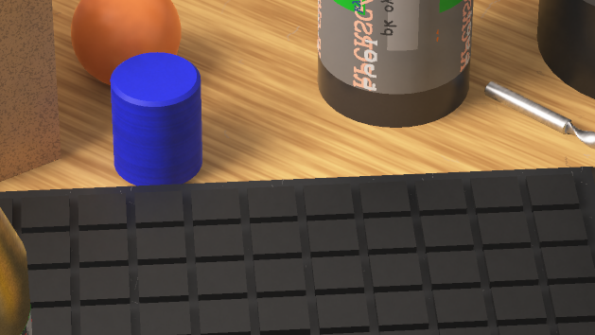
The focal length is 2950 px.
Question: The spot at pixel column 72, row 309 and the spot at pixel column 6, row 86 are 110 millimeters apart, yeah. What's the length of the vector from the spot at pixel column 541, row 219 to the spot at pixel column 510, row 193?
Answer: About 20 millimeters

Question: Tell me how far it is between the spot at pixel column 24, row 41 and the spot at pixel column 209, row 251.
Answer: About 116 millimeters

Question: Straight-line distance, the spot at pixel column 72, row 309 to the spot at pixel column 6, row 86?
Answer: 110 millimeters

